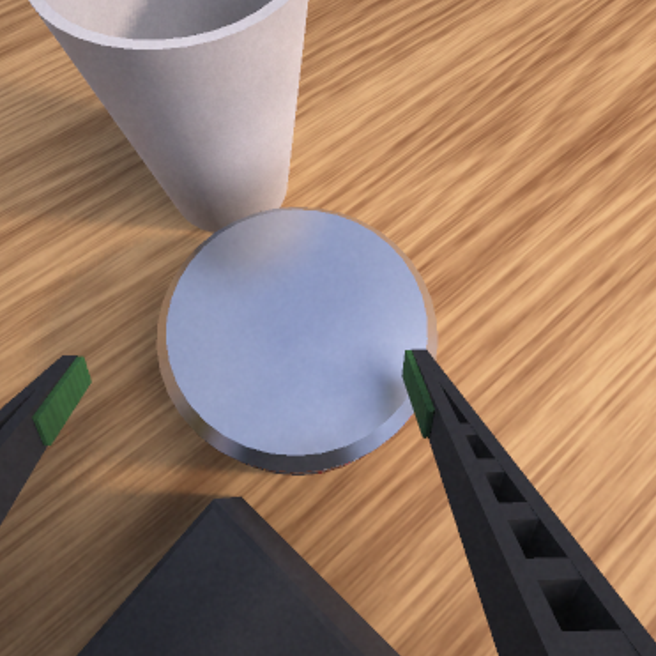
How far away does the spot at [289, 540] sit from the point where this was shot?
14.1 centimetres
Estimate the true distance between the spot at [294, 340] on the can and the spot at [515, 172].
13.5 centimetres
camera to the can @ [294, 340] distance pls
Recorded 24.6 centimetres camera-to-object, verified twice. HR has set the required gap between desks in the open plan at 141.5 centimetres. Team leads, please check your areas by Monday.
24.6 centimetres
